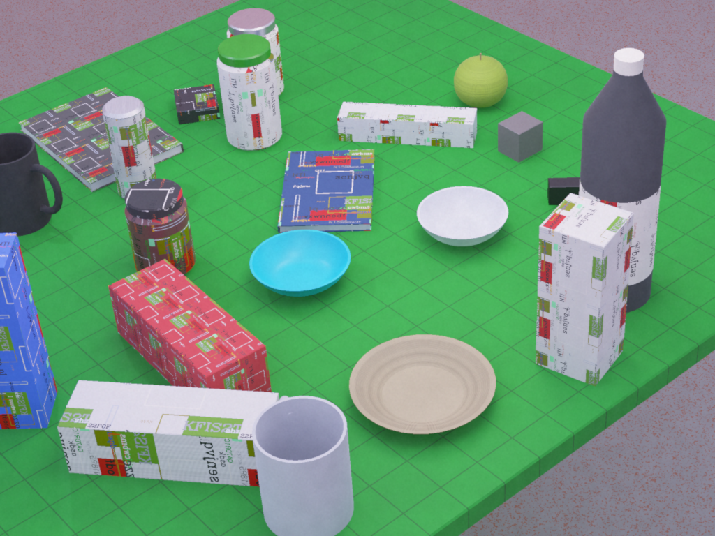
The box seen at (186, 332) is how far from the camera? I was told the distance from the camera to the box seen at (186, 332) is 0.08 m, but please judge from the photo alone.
1.48 m
